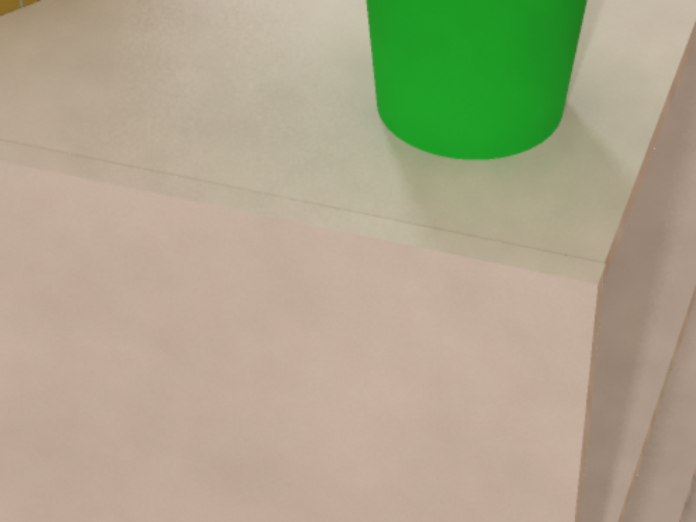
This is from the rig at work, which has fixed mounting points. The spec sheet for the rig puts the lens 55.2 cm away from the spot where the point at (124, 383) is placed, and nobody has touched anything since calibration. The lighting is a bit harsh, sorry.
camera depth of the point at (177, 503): 57 cm
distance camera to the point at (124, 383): 55.2 cm
